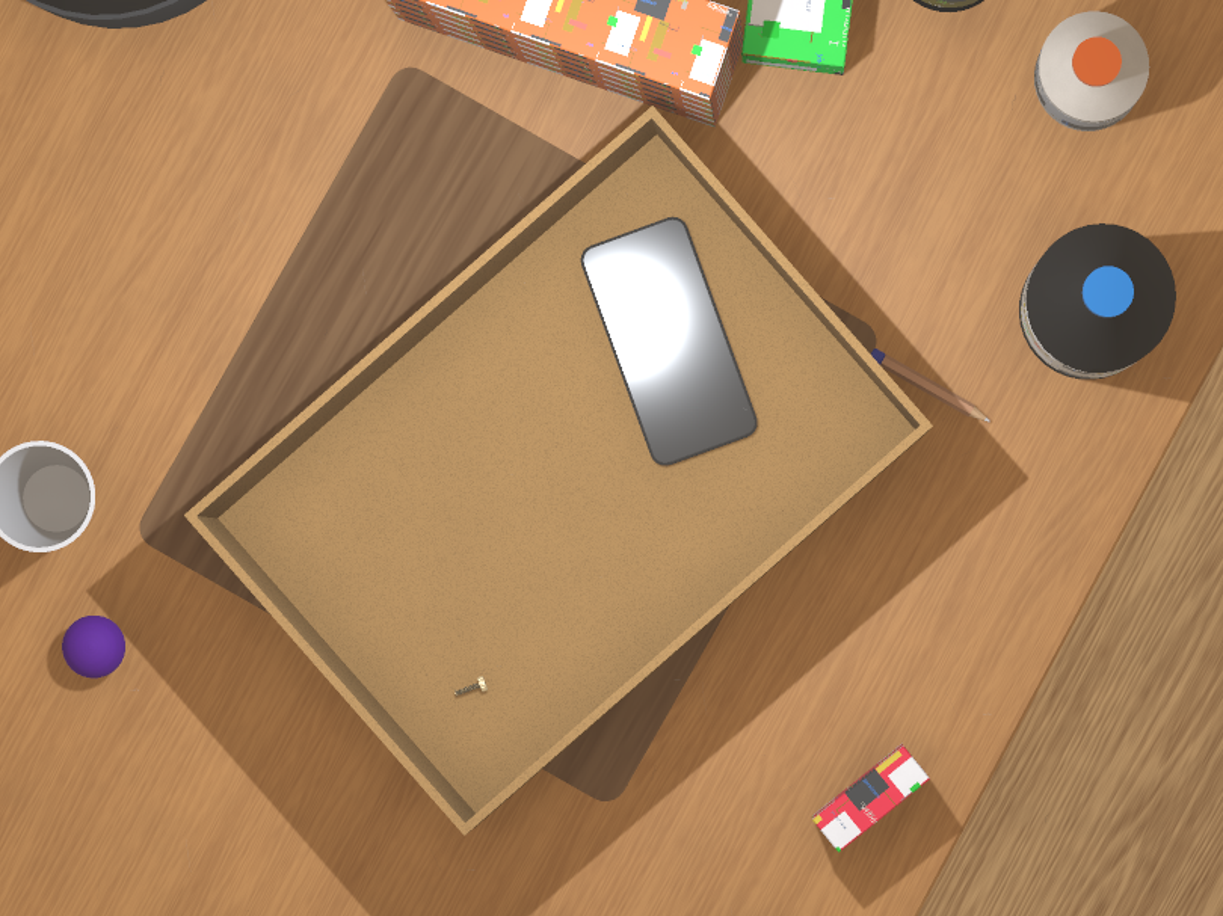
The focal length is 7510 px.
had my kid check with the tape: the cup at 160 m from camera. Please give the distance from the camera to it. 160 m can't be right. It looks like about 4.75 m.
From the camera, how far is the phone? Approx. 4.74 m
